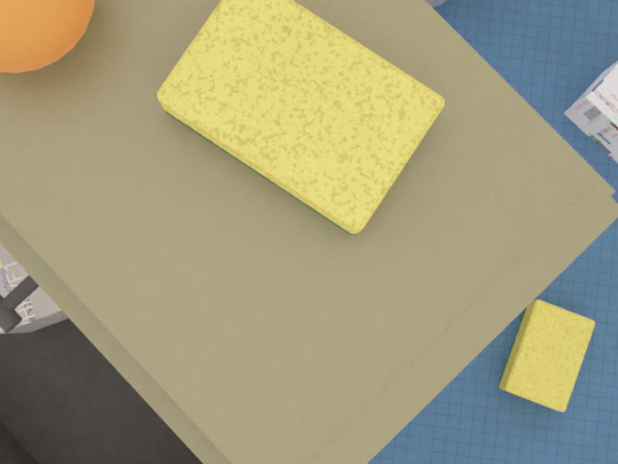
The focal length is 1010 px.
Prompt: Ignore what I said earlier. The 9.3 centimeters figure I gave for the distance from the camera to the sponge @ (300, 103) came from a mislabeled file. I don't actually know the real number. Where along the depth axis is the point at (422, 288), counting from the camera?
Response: 44.7 centimeters

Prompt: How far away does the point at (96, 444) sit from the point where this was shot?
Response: 67.4 centimeters

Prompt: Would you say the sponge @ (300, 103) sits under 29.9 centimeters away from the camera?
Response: No

